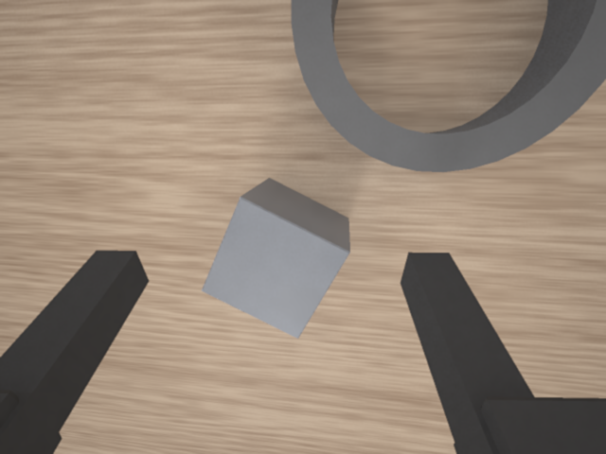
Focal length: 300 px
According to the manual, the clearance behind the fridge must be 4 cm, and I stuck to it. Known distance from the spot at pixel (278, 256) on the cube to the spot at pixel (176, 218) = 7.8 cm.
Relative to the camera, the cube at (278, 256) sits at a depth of 10.9 cm.
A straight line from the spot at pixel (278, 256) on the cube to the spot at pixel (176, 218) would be 7.8 cm long.
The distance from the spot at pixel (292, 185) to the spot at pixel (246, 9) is 7.6 cm.
